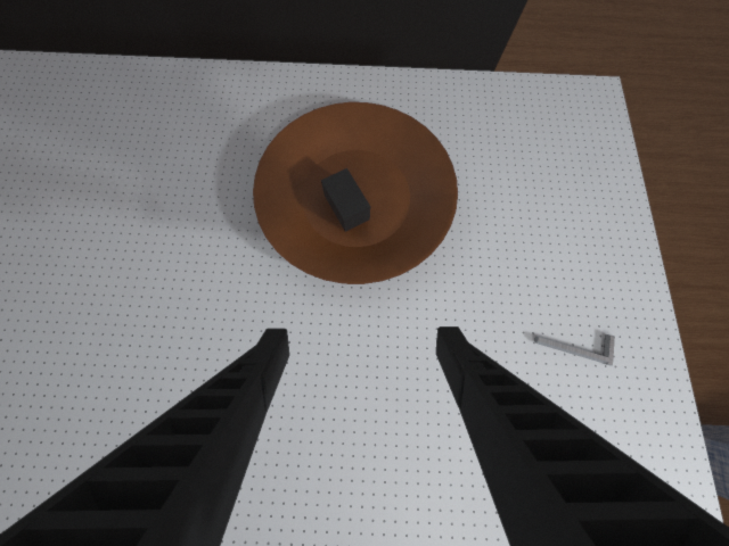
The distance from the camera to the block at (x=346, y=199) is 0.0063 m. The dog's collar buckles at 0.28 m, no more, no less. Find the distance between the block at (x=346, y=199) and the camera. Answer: 0.0063 m can't be right. It looks like about 0.248 m.
